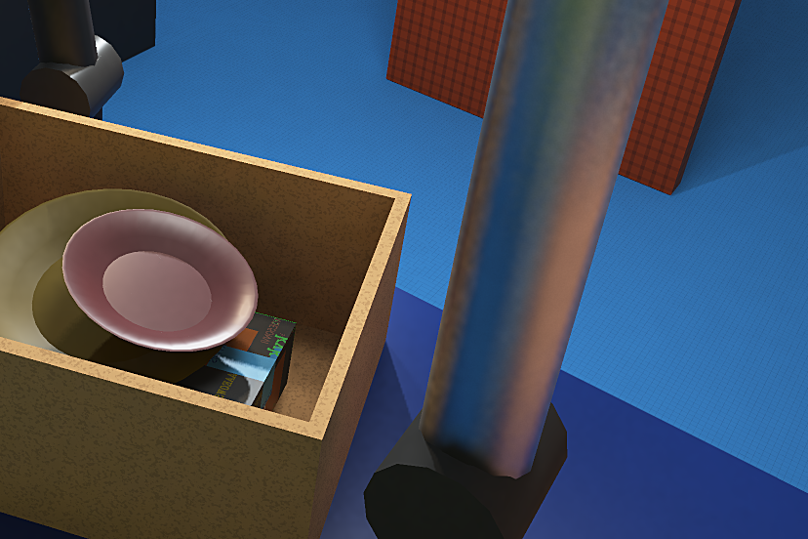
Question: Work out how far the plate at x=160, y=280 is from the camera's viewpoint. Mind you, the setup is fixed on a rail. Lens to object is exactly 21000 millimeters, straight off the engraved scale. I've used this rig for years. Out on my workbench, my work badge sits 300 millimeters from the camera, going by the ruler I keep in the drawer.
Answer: 21000 millimeters can't be right. It looks like about 910 millimeters.

